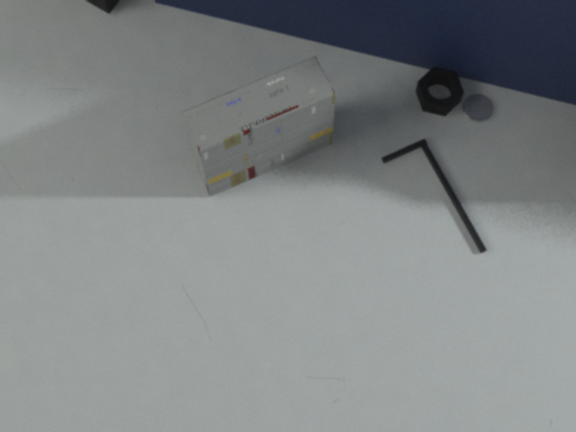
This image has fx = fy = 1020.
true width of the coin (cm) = 2
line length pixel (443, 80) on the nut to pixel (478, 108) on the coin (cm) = 3
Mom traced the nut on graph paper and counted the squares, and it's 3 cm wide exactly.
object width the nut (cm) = 3
